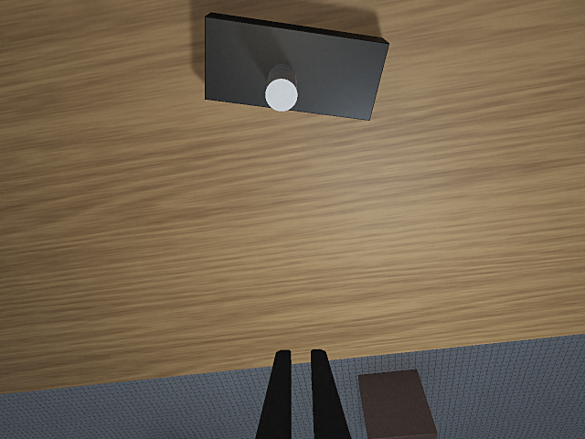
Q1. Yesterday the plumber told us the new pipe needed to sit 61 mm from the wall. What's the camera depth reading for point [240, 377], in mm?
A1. 2237 mm

